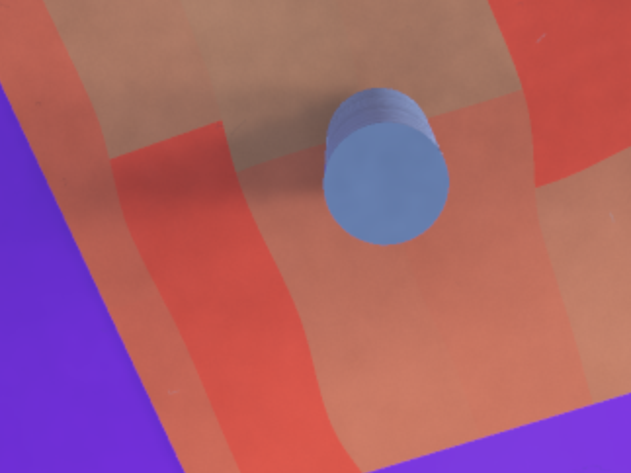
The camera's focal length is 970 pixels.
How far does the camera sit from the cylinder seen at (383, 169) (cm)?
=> 19.5 cm.
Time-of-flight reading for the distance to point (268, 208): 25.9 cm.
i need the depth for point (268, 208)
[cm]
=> 25.9 cm.
